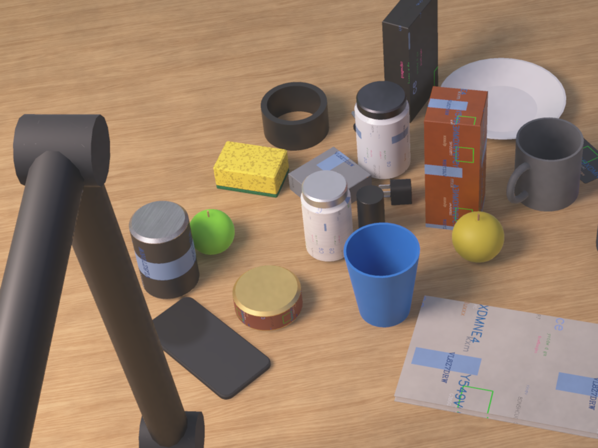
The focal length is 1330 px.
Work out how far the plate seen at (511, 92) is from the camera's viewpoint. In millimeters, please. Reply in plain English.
About 1909 mm from the camera.
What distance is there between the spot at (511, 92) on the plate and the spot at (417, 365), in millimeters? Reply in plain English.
Around 523 mm.
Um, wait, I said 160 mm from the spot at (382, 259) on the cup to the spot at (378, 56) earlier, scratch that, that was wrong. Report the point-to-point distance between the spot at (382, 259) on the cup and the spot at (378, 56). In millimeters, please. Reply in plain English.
472 mm
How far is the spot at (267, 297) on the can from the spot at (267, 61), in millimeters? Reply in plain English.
That's roughly 513 mm.
